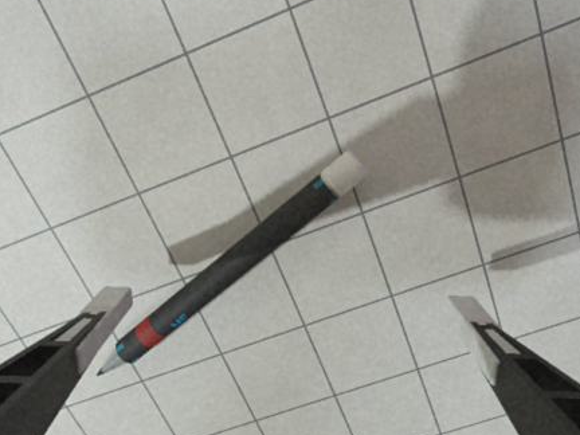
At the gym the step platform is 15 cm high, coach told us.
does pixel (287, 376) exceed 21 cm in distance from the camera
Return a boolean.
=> False
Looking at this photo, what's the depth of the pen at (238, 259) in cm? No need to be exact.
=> Approx. 14 cm
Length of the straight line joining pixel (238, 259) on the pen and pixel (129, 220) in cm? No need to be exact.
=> Approx. 4 cm
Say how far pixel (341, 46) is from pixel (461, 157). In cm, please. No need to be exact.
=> Approx. 5 cm
